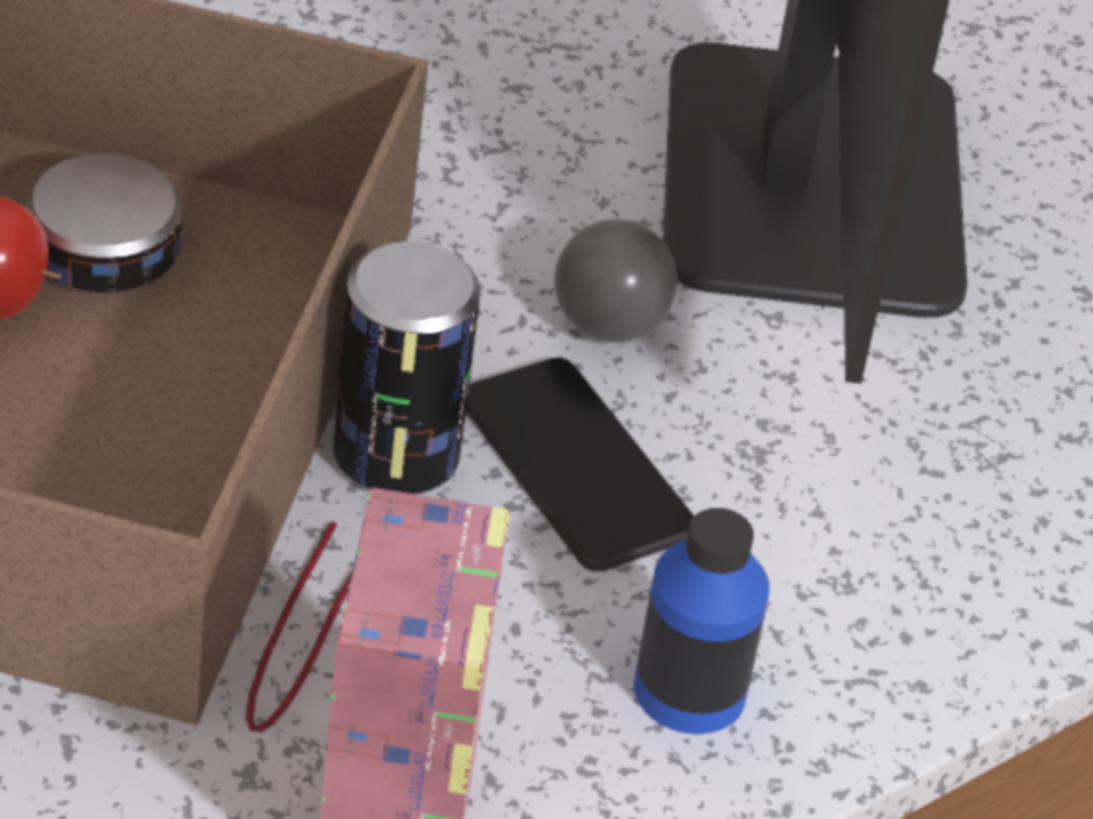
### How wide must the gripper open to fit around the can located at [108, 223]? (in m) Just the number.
0.07

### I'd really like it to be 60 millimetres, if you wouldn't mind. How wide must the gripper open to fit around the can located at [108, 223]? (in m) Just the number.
0.07

